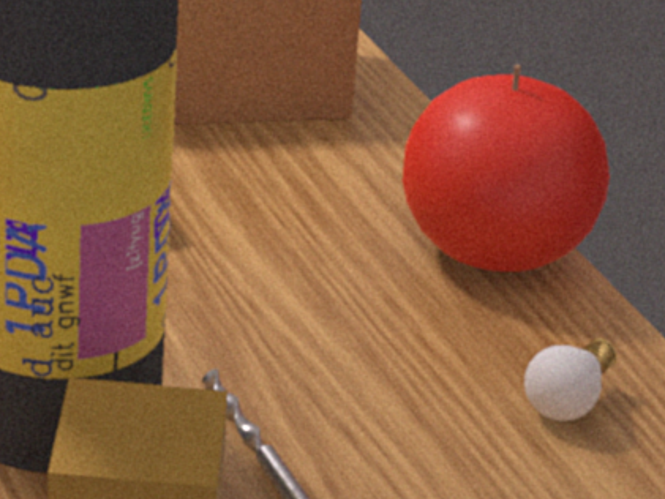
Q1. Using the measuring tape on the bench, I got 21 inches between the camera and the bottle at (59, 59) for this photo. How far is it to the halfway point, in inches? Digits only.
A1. 10.5

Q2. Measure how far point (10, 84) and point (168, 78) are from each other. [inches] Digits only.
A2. 1.6

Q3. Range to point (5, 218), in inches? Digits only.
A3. 21.9

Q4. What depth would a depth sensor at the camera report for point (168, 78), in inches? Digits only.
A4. 21.9

